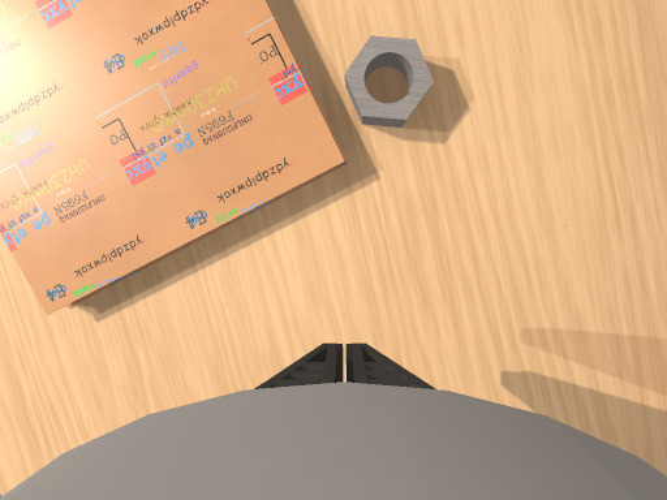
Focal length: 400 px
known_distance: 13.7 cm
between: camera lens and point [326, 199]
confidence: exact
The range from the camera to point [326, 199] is 13.7 cm.
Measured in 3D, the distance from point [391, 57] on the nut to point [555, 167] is 6.4 cm.
